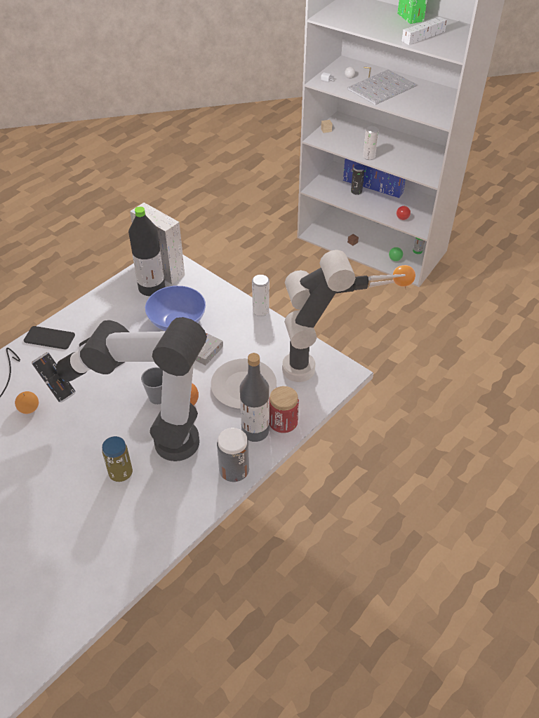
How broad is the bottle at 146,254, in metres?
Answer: 0.09
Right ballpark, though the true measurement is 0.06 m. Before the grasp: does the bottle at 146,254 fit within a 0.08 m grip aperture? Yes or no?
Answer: yes
